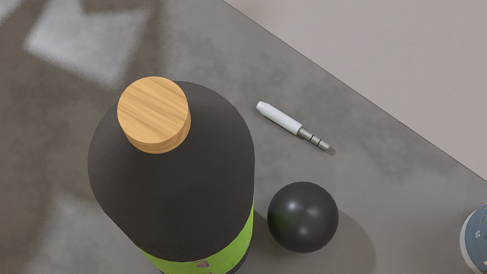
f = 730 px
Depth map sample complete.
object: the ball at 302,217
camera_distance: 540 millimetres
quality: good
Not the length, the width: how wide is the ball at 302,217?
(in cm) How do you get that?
Depth = 54.0 cm (as stated)
Edge pixels: (277, 192), (328, 242)
Size in pixels = √((328 − 277)² + (242 − 192)²) = 71 px
Real size = depth × size in pixels / focal length = 54.0 × 71 / 730 = 5.3 cm
